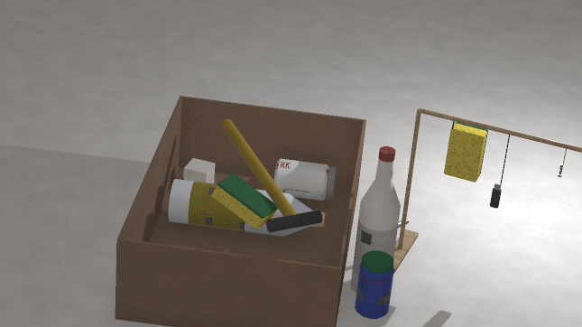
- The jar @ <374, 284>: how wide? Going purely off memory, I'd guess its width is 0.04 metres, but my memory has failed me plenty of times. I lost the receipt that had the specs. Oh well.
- 0.06 metres.
